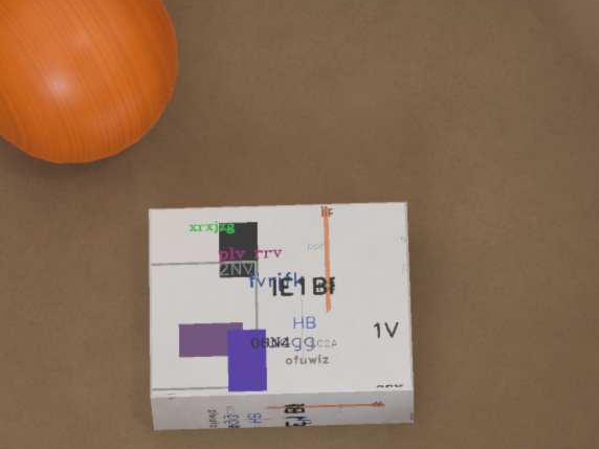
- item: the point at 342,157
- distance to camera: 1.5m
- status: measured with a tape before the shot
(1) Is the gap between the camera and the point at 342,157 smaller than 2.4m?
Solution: yes
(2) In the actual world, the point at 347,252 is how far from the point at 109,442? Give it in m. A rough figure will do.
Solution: about 0.1m
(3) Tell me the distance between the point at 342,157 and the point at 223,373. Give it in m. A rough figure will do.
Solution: about 0.1m
